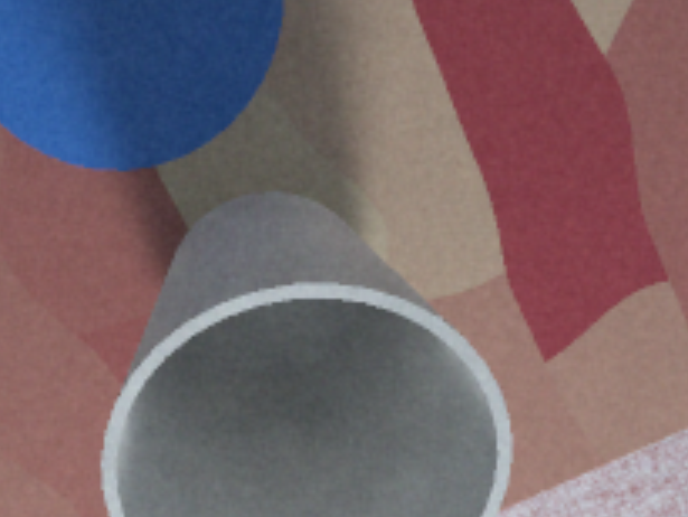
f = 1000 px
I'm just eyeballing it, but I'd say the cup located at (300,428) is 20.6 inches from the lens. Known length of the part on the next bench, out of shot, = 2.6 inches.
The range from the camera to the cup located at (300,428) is 11.3 inches.
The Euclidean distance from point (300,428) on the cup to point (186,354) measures 1.6 inches.
